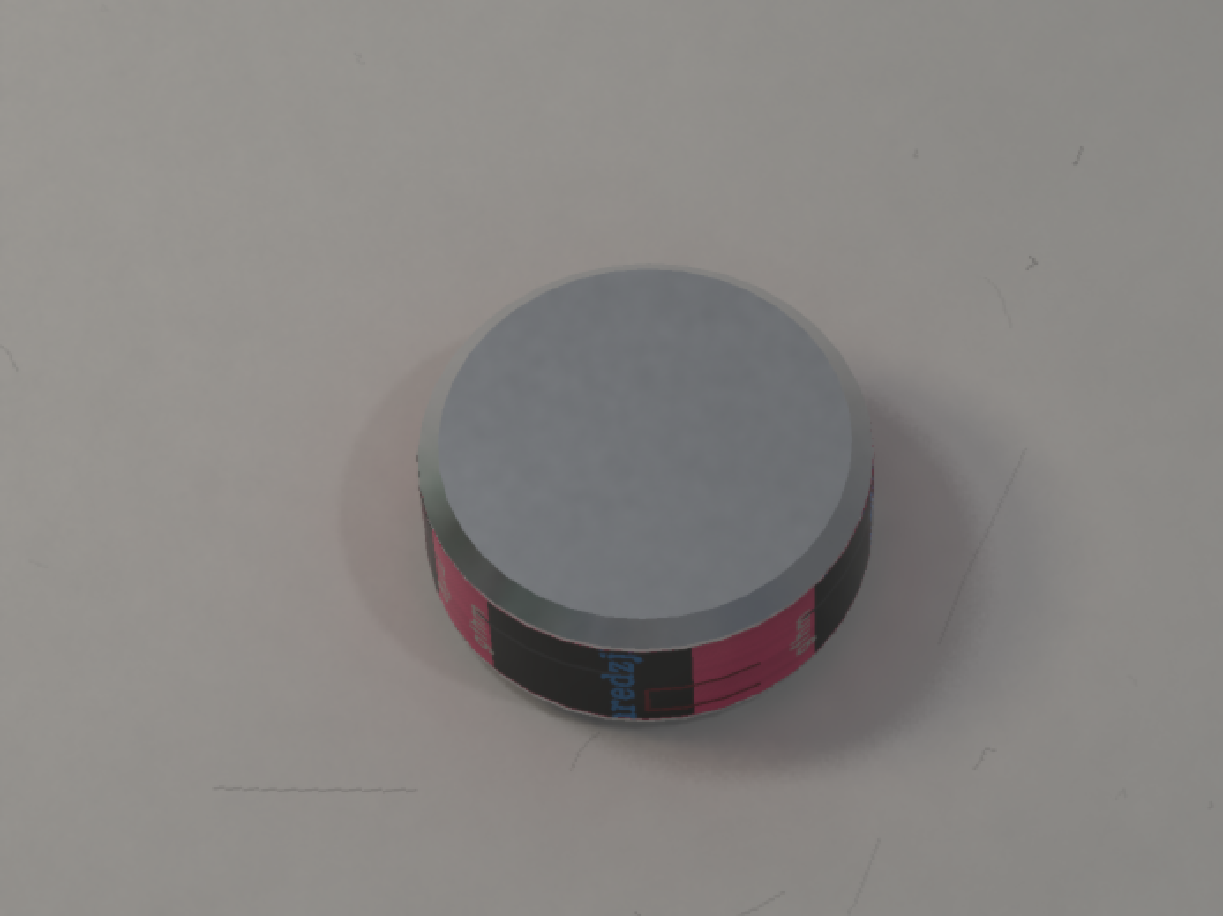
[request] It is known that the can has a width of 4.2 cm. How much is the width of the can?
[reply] 4.2 cm
